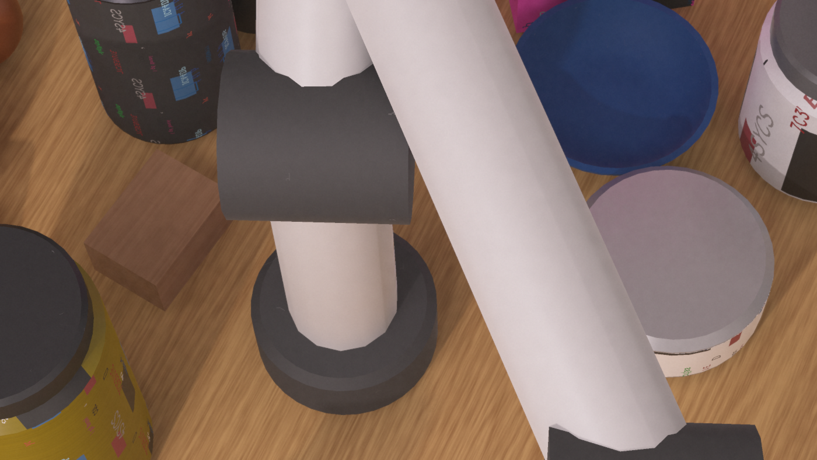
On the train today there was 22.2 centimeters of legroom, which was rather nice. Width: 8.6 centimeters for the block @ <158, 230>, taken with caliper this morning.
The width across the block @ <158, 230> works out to 8.6 centimeters.
